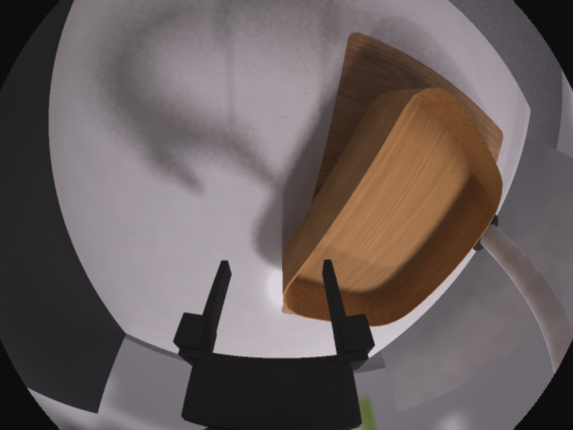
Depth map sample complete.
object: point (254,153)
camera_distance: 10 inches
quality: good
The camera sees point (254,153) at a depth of 10 inches.
